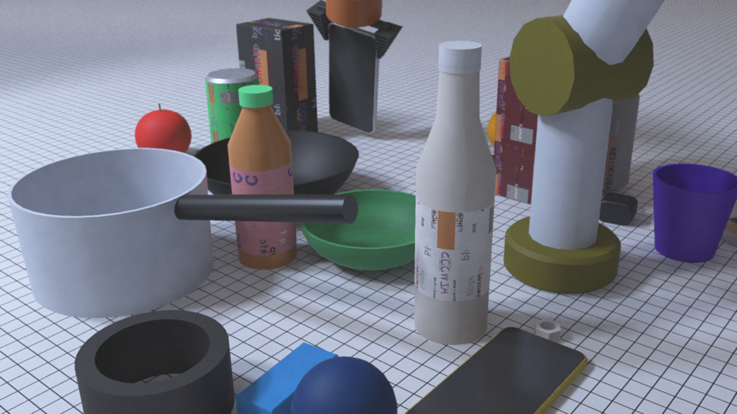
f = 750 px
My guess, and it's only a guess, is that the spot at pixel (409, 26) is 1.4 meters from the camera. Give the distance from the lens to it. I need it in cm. 188.5
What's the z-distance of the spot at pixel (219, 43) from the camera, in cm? 172.1
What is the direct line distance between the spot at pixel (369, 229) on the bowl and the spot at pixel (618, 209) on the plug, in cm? 26.2
